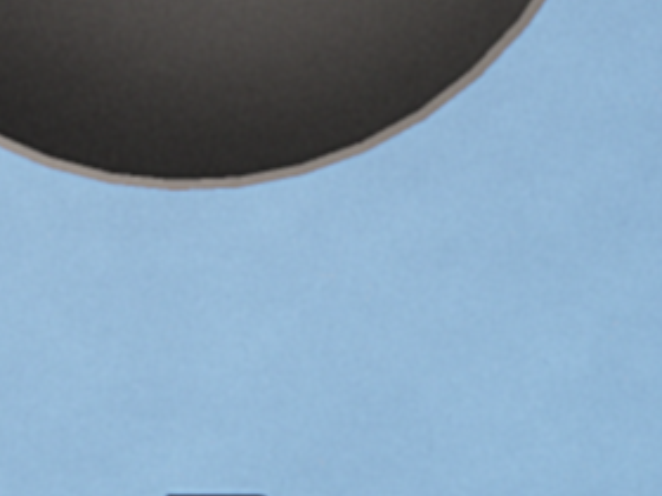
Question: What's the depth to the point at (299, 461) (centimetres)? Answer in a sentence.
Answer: The range from the camera to the point at (299, 461) is 52.2 cm.

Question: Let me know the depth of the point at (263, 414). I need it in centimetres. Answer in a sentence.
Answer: The depth at the point at (263, 414) is 51 cm.

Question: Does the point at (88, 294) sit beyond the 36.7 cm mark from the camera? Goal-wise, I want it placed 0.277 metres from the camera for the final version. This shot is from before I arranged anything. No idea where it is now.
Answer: yes

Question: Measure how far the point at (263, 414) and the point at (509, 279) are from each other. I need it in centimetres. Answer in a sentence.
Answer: In the real scene, the point at (263, 414) and the point at (509, 279) are separated by 9.9 cm, point to point.

